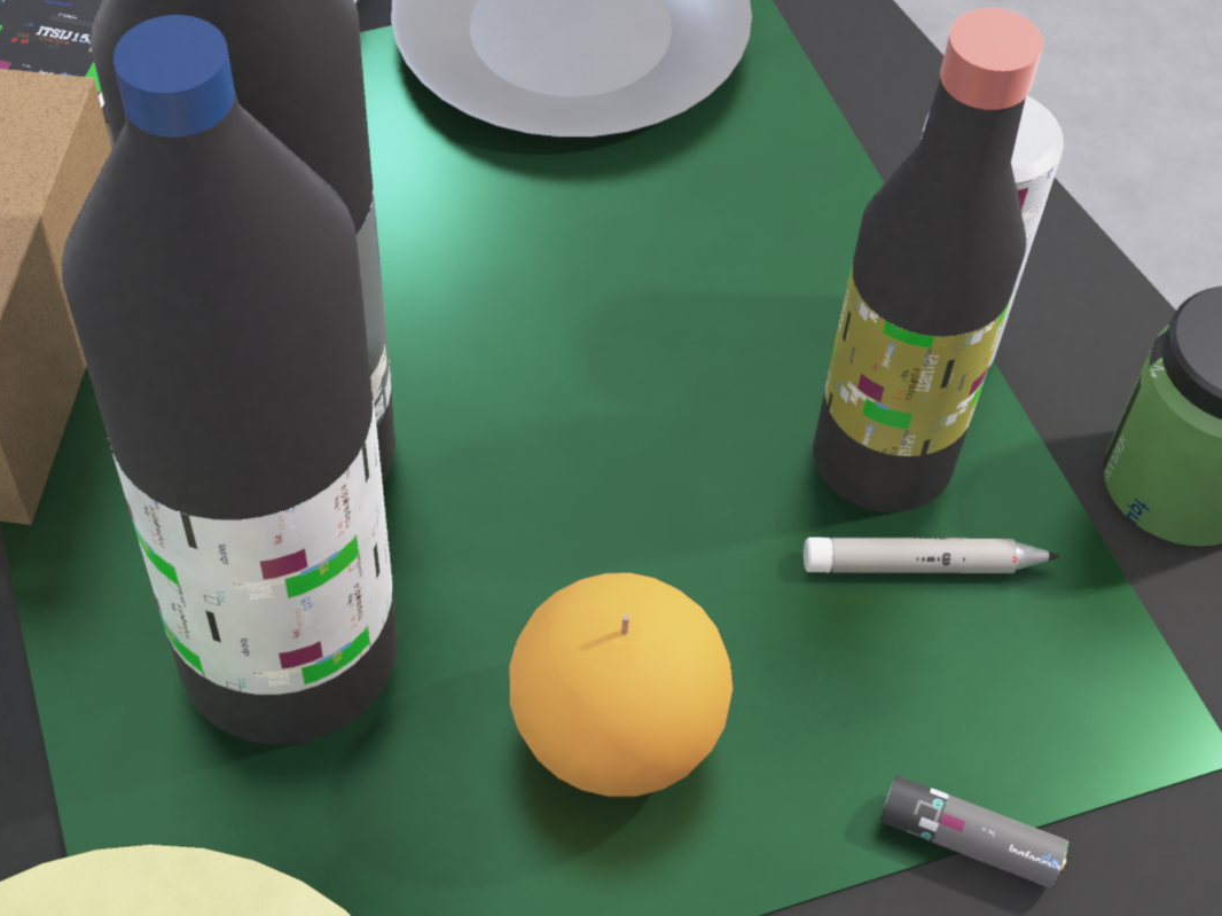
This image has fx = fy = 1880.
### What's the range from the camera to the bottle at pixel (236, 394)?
21.5in

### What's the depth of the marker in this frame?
29.7in

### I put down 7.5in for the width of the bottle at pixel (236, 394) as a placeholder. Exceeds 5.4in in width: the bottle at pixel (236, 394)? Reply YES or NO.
NO

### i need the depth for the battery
26.8in

